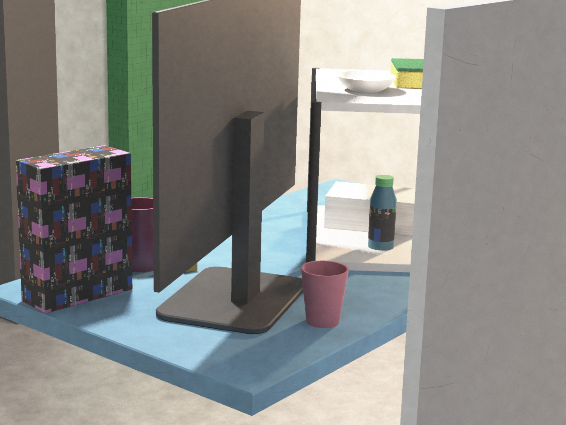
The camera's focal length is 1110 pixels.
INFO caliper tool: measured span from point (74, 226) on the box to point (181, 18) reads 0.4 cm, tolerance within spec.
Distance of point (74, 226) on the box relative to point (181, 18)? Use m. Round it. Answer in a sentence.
That 0.4 cm doesn't fit this picture. I'd estimate 0.4 meters.

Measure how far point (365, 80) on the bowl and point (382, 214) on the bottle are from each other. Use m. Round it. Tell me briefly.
Looks like 0.2 meters.

